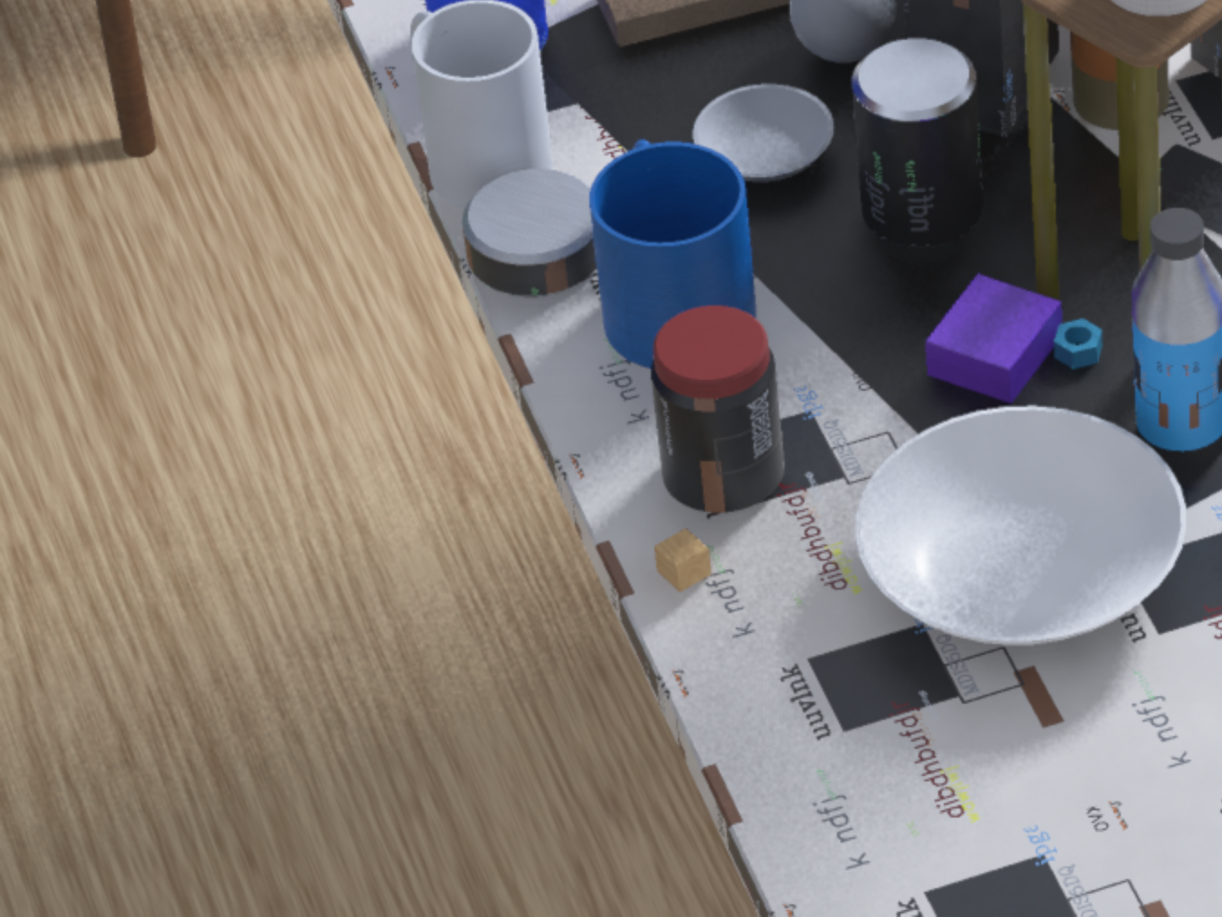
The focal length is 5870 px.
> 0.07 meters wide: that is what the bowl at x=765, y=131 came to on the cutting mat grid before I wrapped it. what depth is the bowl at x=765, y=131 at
Roughly 2.97 meters
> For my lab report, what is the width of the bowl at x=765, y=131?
0.07 meters
